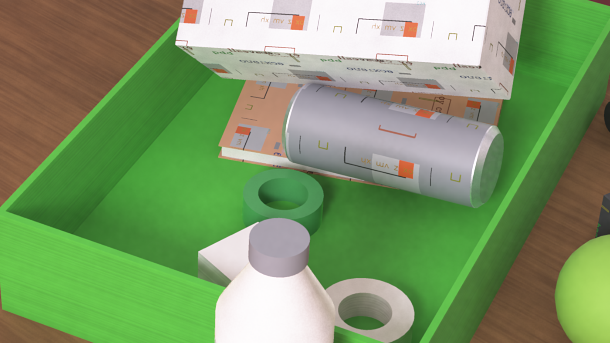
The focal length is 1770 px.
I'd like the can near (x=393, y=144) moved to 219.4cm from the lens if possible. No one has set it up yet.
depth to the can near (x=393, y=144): 109.9cm
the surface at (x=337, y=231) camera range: 112.3cm
